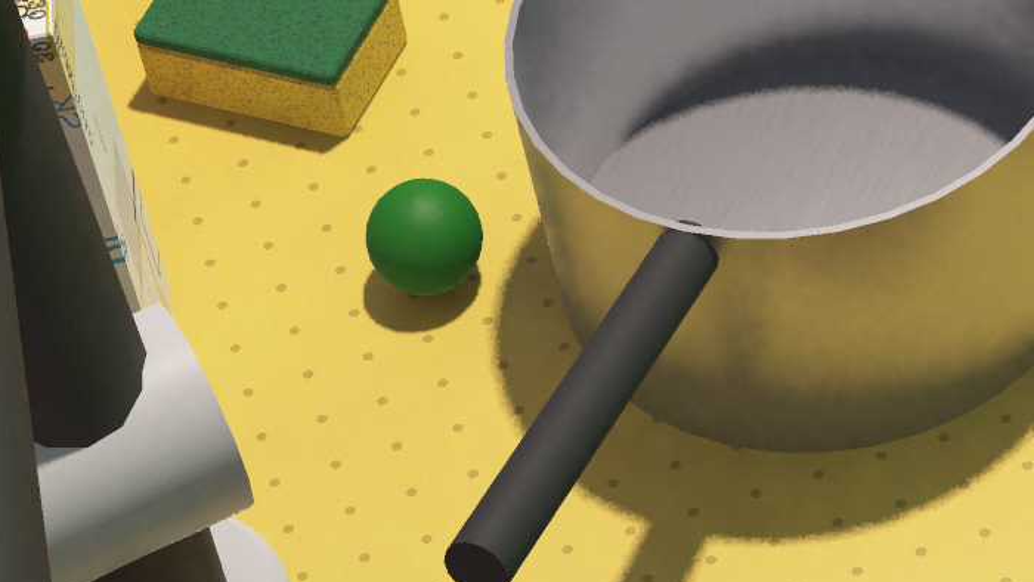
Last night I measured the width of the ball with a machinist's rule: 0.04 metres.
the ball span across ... 0.04 metres
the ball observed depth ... 1.56 metres
